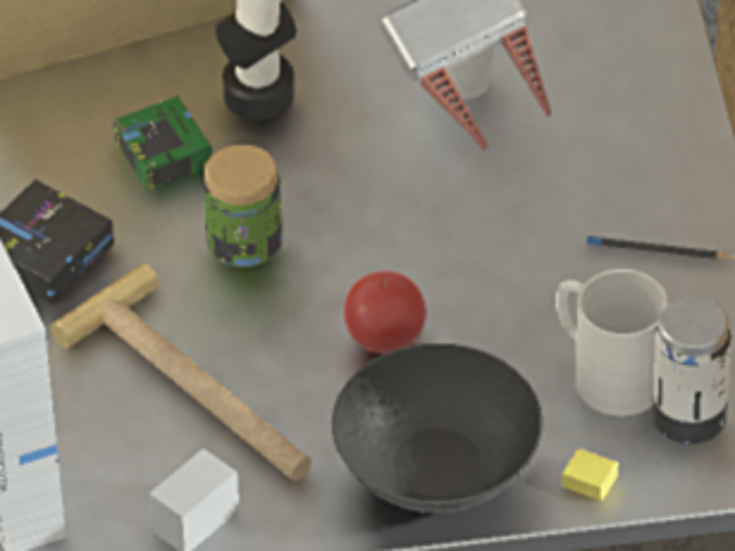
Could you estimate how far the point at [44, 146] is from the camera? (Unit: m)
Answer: 4.7 m
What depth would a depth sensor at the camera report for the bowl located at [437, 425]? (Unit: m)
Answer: 4.5 m
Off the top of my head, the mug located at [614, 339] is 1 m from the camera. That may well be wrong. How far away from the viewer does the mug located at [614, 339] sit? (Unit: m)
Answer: 4.4 m
